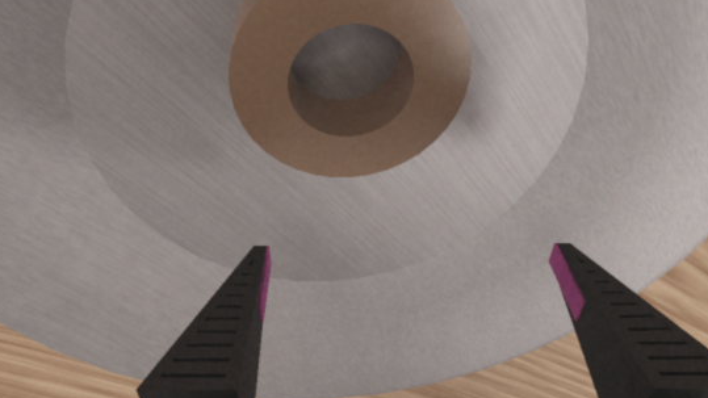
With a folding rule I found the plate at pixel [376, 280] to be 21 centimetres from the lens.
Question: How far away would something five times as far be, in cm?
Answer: 105 centimetres.

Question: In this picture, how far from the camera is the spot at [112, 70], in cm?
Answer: 13.9 centimetres.

